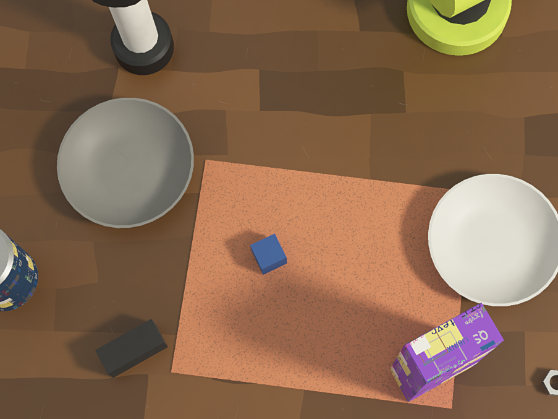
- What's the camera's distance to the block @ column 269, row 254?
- 115.6 cm
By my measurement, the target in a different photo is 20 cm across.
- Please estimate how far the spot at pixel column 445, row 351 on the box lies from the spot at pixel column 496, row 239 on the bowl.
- 25.3 cm
